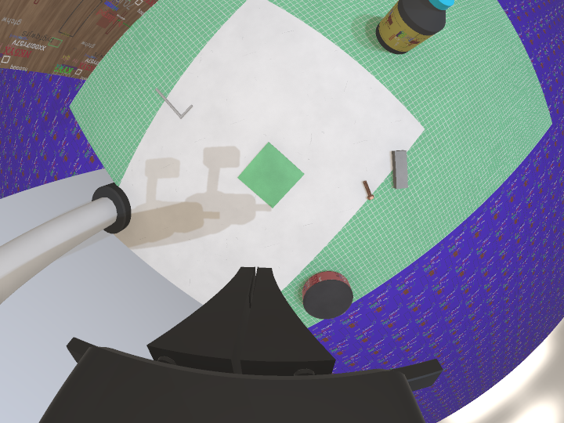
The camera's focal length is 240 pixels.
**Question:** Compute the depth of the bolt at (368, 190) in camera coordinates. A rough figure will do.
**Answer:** 0.34 m

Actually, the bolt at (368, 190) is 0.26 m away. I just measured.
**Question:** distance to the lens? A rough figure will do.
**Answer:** 0.26 m

